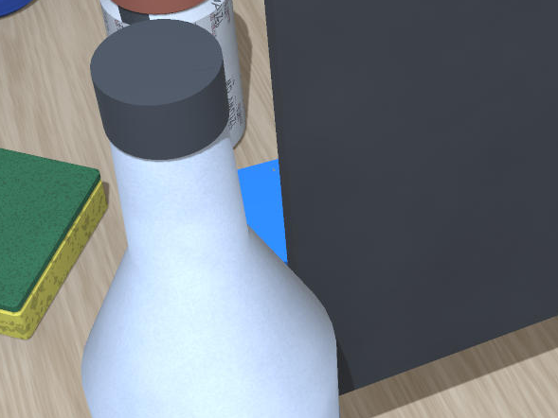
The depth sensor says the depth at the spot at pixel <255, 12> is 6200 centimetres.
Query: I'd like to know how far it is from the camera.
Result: About 76.5 centimetres, going by the photo. Is 6200 centimetres a typo?
